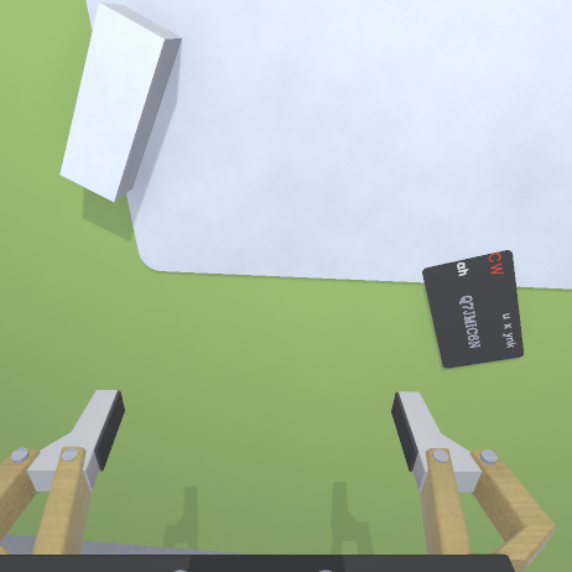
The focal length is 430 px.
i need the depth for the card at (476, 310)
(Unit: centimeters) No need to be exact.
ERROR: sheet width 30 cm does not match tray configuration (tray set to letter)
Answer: 29 cm
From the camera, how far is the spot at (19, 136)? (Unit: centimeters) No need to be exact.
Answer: 27 cm
